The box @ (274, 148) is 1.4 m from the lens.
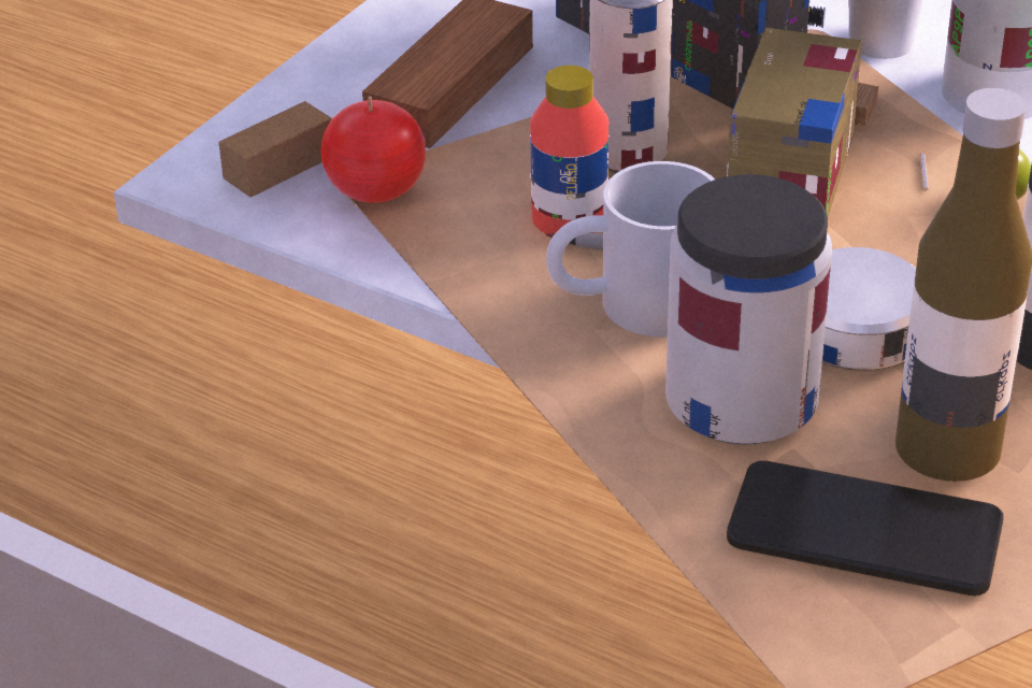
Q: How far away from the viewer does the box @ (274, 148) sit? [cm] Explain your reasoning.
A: Distance from the camera ≈ 140.0 cm (your figure)
Answer: 140.0 cm
